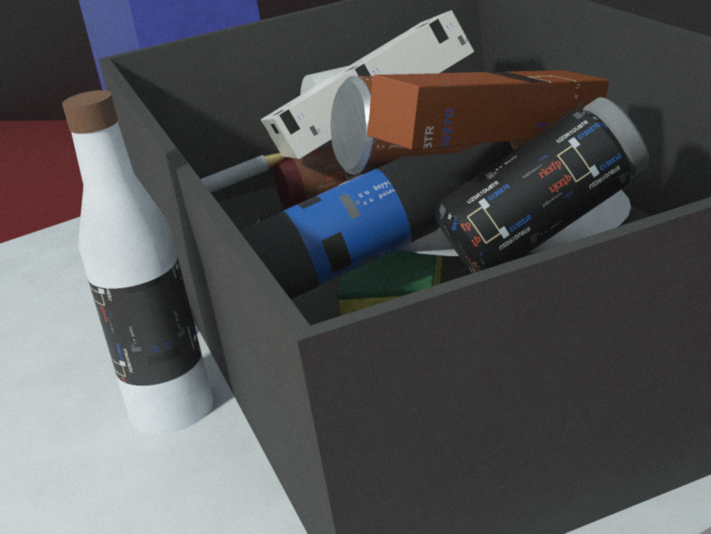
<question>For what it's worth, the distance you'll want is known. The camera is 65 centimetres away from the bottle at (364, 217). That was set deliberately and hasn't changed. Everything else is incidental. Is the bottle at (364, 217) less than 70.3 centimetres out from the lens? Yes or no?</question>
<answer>yes</answer>
